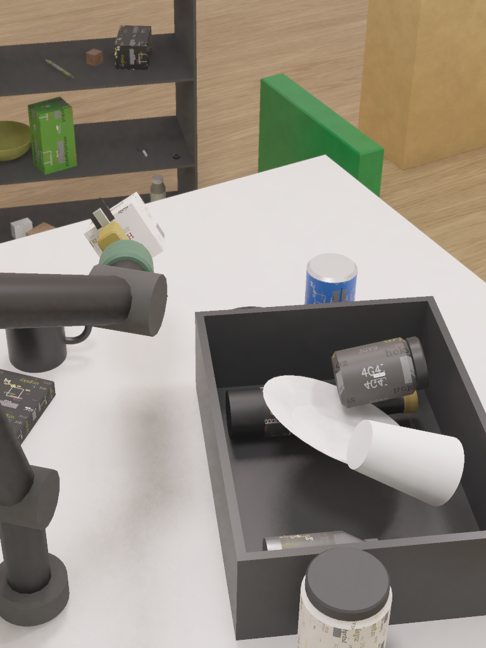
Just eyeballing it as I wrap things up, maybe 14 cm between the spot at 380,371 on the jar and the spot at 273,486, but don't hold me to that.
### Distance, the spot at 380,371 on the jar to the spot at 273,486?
Estimated: 18.3 cm.

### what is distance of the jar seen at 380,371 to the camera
Somewhere near 132.8 cm.

